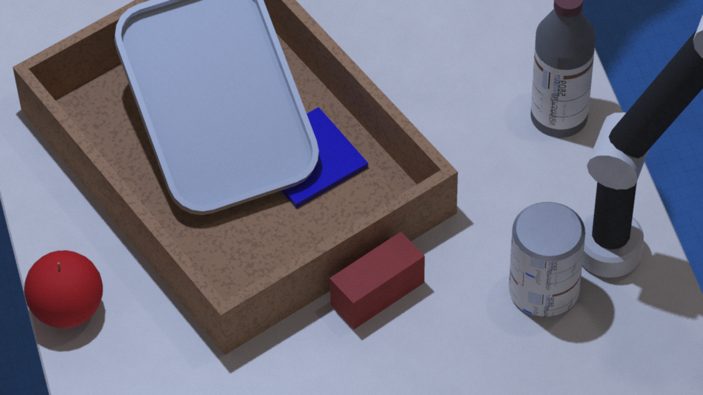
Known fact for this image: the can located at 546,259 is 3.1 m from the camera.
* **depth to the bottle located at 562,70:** 3.3 m
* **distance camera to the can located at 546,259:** 3.1 m
